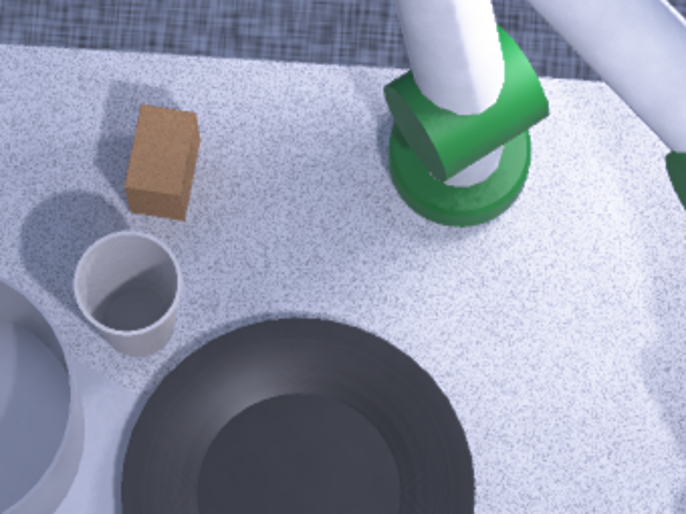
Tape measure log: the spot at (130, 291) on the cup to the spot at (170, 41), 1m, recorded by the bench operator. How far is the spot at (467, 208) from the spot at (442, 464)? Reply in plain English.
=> Straight line: 0.19m.
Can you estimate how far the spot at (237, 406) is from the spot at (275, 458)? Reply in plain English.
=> Straight line: 0.05m.
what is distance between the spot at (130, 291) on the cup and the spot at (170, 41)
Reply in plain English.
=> Based on your figure, 1m.
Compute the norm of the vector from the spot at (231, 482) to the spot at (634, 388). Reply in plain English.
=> 0.31m
